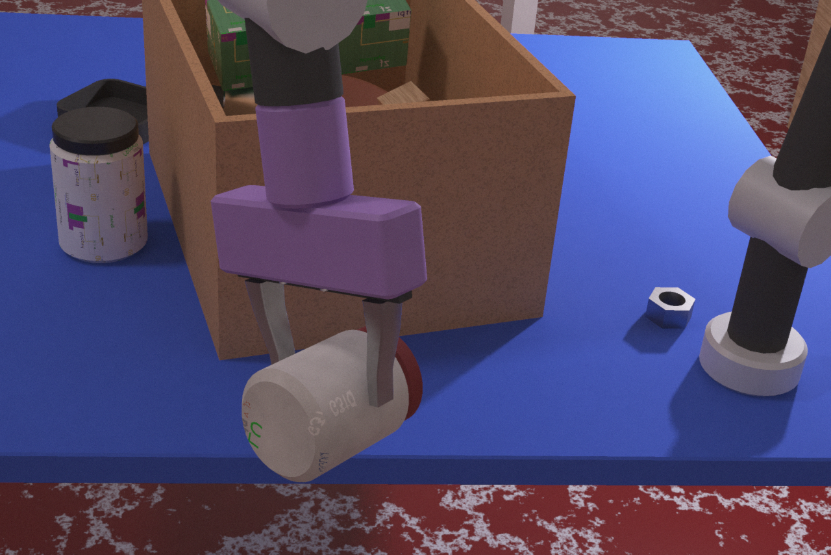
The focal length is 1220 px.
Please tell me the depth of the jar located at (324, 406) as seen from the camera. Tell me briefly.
71.3 centimeters.
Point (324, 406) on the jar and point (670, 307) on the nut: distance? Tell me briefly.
Straight line: 49.9 centimeters.
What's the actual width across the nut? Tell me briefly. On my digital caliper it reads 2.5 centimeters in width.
2.5 centimeters wide.
